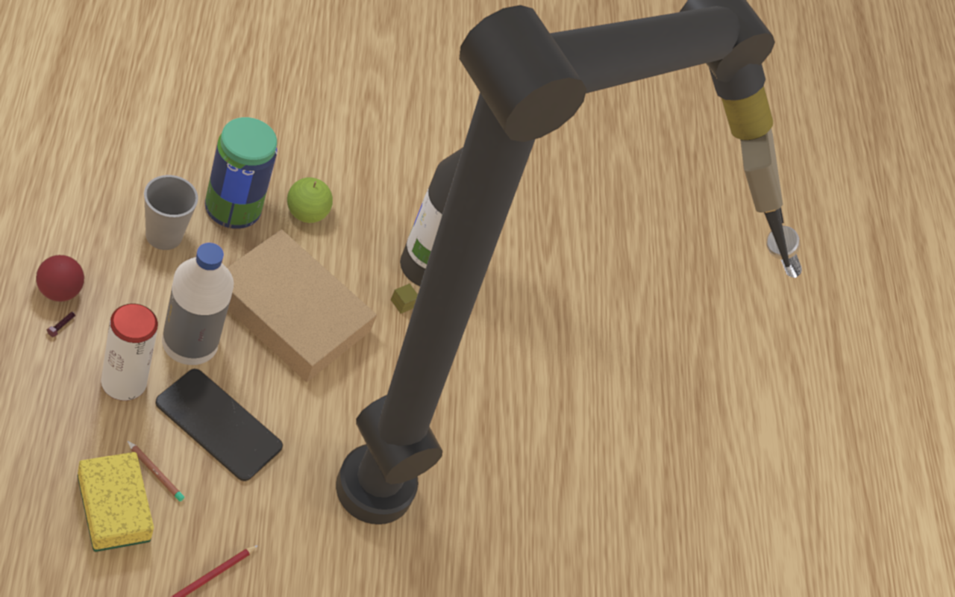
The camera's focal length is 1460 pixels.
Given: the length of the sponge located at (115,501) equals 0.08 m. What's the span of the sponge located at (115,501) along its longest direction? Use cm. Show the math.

Physical size ≈ 8.0 cm (your figure)
So the length is 8.0 cm.
